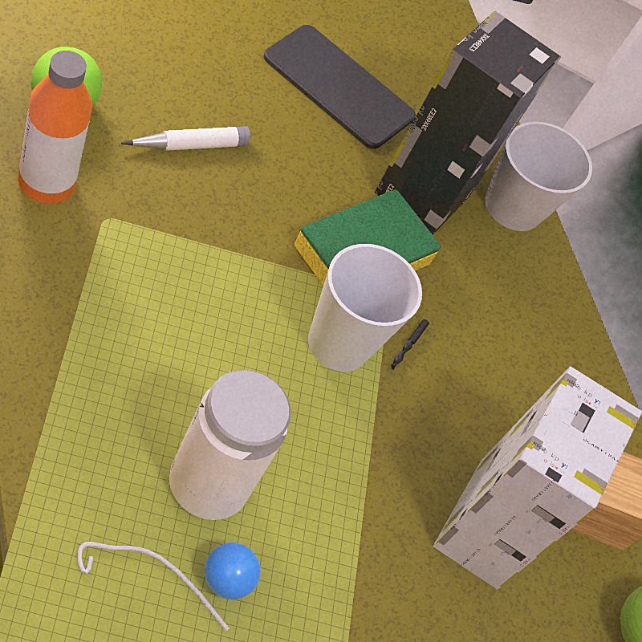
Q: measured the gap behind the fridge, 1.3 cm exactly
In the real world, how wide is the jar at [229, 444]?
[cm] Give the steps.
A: Depth ≈ 92.1 cm
Edge pixels: (192, 422), (266, 467)
Apparent size = √((266 − 192)² + (467 − 422)²) = 87 px
Focal length ≈ 1260 px
Physical size = depth × apparent size / focal length = 92.1 × 87 / 1260 = 6.4 cm
